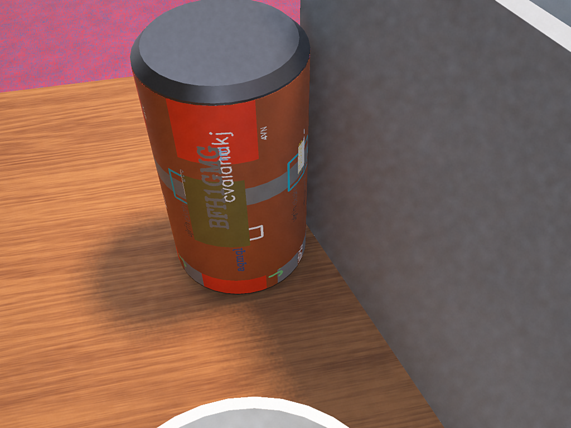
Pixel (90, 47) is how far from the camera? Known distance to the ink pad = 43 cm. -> 196 cm
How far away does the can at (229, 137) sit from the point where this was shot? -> 20.2 cm
